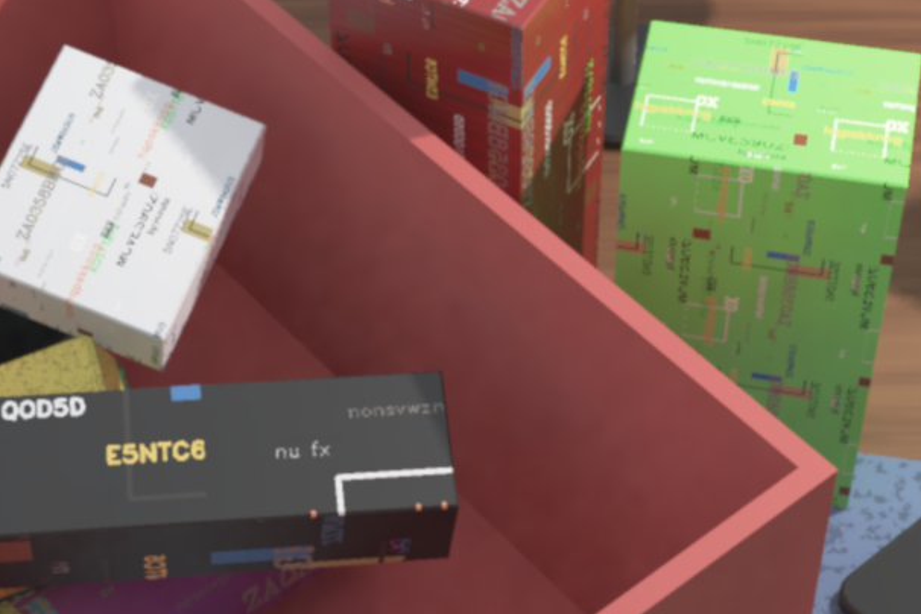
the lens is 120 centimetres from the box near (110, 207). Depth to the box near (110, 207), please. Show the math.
Distance ≈ 120.0 cm (given)
So the depth is 120.0 cm.
